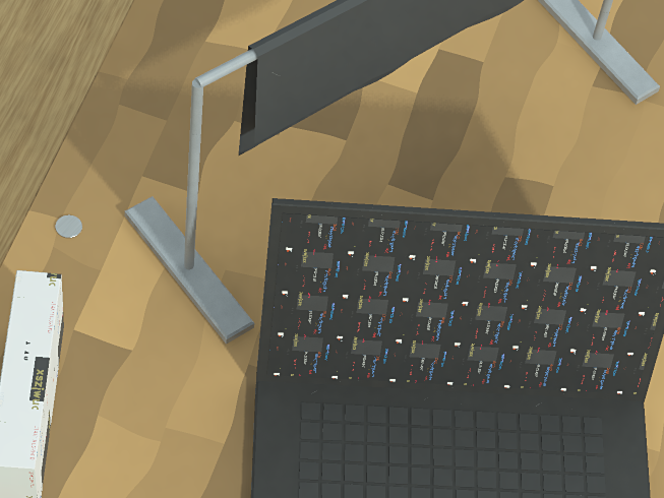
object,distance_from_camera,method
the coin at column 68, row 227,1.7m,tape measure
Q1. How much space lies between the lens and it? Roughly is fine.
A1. 1.7m.

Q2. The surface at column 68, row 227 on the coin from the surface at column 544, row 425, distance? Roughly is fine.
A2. Approximately 0.4m.

